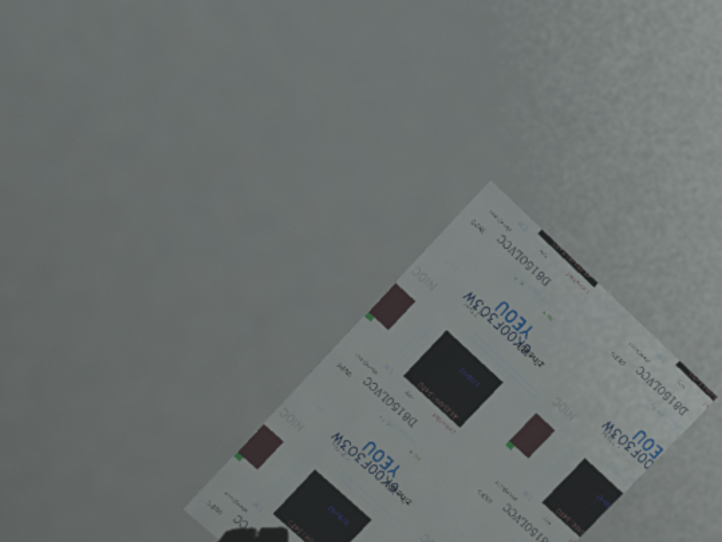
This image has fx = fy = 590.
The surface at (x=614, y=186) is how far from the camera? 0.378 metres.
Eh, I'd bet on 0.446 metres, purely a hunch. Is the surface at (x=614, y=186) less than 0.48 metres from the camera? Yes.
